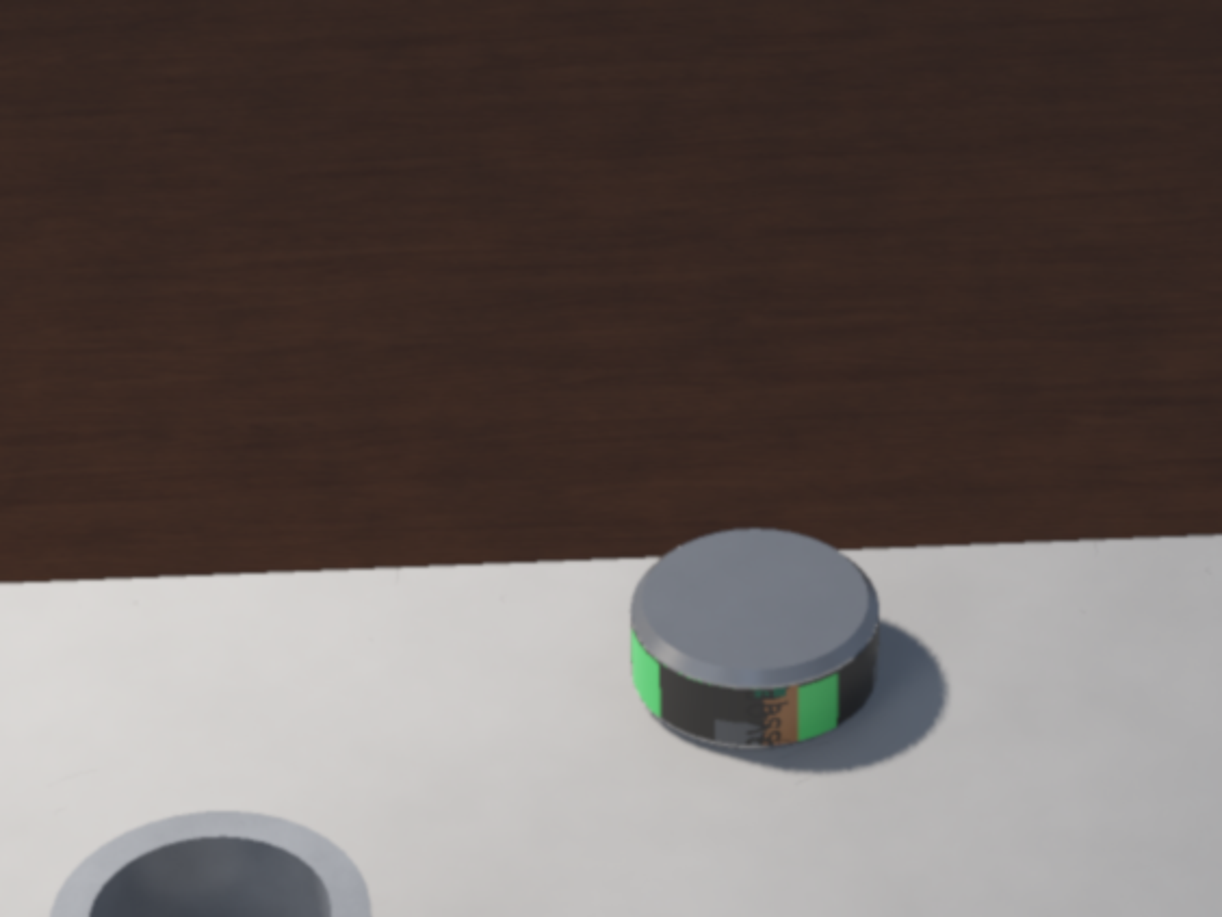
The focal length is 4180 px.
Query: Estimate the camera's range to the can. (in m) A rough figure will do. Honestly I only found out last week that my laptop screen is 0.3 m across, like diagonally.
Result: 1.4 m
